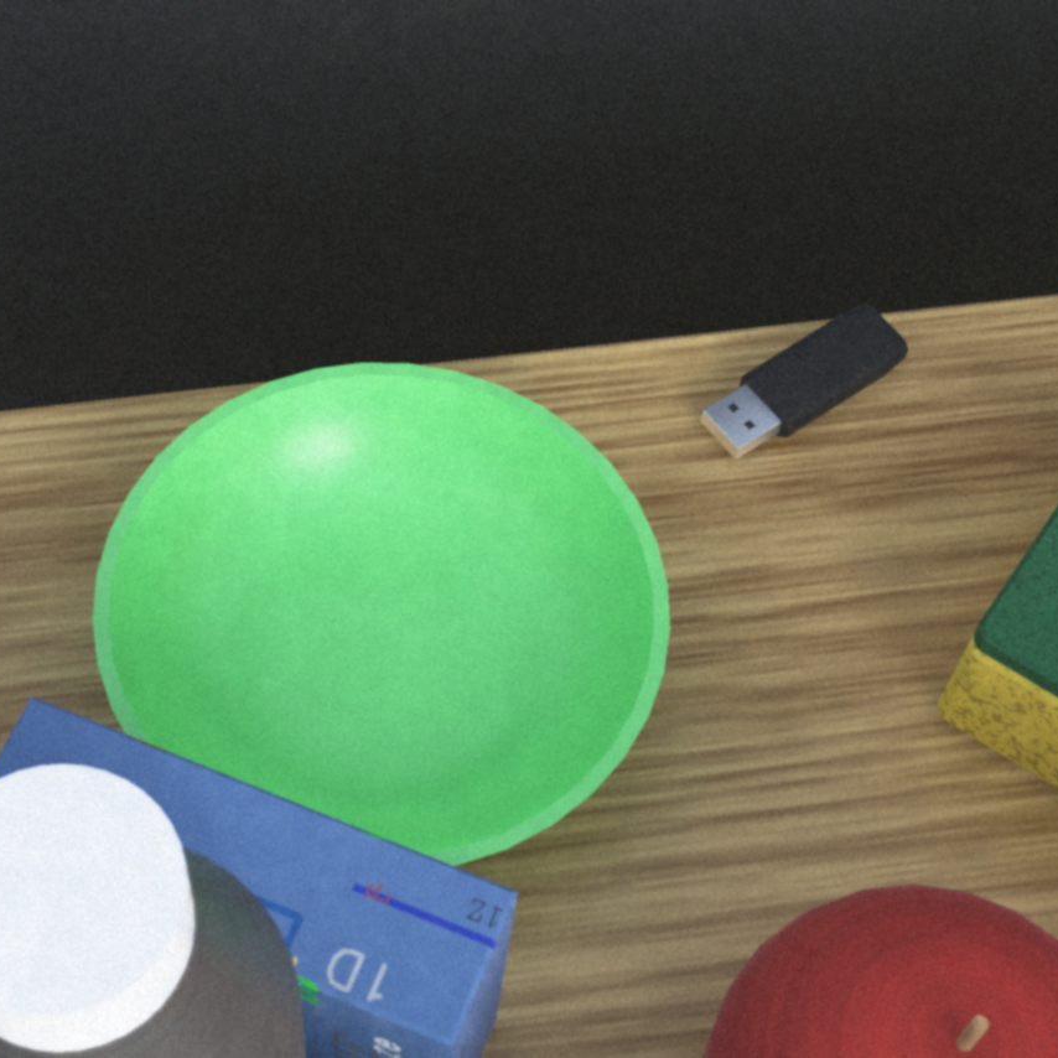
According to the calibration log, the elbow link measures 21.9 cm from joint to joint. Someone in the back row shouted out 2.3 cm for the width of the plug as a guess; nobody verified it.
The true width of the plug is 1.7 cm.
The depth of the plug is 47.3 cm.
